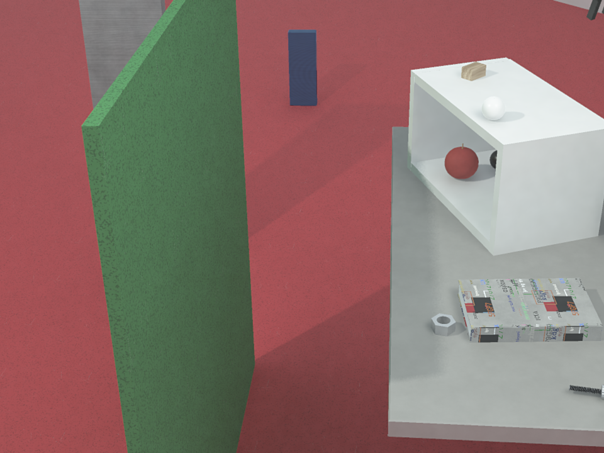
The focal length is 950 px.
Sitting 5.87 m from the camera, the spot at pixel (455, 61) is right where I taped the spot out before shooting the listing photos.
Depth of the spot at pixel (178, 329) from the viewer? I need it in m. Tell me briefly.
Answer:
The depth is 2 m.
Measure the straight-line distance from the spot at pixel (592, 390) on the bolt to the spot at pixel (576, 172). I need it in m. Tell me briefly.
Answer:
I get 0.58 m.
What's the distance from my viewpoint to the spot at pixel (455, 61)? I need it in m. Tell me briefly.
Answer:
5.87 m.
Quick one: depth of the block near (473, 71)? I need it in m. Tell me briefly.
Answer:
The camera is 2.31 m from the block near (473, 71).
